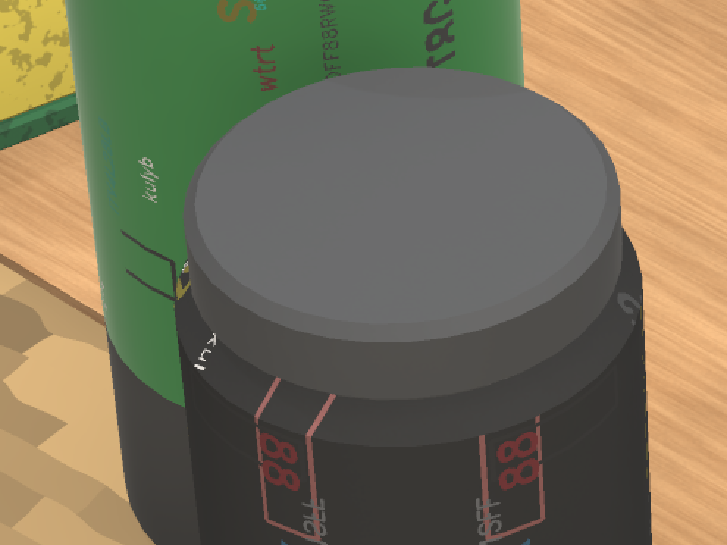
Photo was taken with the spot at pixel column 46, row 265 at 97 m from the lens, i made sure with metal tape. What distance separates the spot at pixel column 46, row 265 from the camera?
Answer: About 96.9 centimetres, going by the photo. Is 97 m a typo?
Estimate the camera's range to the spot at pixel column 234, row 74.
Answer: It's roughly 81.9 centimetres from the lens.
